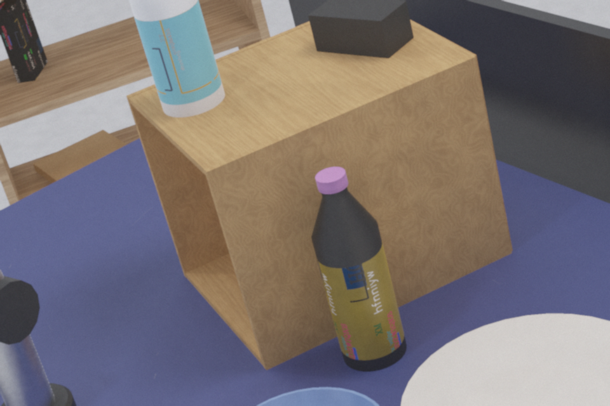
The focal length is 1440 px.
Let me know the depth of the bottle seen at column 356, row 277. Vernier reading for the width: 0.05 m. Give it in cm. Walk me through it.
Actual span ≈ 5.0 cm (from the question)
Edges: (321, 277), (386, 260)
Apparent span = √((386 − 321)² + (277 − 260)²) = 67 px
Distance from the camera = focal length × actual span / apparent span = 1440 × 5.0 / 67 = 107.5 cm
